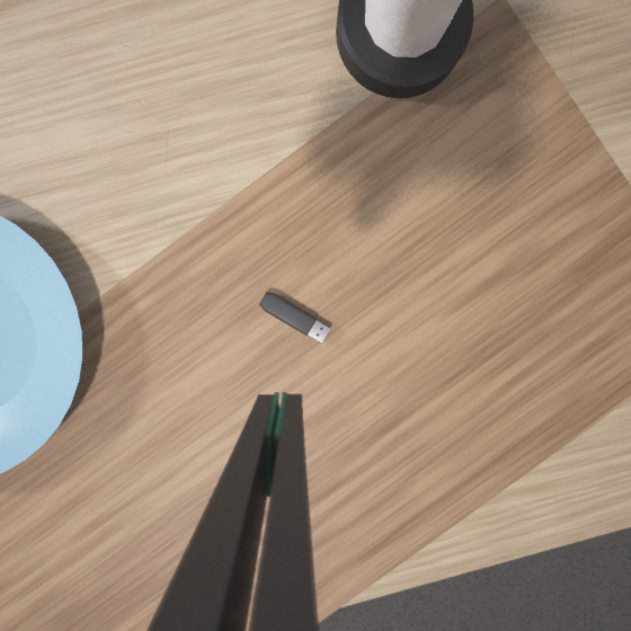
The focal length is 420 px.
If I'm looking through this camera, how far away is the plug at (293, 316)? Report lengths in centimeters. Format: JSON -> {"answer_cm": 29.2}
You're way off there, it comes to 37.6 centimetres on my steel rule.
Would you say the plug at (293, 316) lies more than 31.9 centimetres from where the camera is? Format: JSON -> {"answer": true}
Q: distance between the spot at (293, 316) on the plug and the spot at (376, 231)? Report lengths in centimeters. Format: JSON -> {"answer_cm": 11}
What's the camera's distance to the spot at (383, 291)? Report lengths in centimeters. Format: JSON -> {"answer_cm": 38.8}
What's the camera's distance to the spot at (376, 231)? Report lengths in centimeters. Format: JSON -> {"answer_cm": 38.5}
